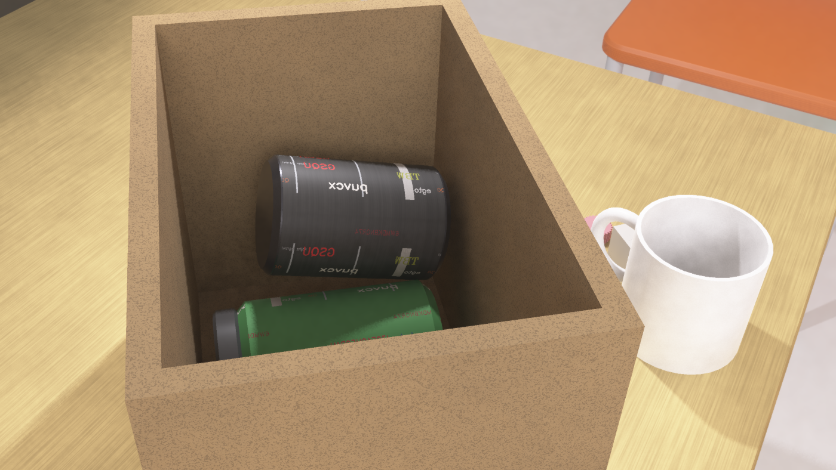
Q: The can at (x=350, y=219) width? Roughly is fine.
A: 7 cm
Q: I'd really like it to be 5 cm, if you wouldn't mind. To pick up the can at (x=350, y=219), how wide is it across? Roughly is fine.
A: 7 cm
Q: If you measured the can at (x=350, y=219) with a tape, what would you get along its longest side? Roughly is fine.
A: 12 cm
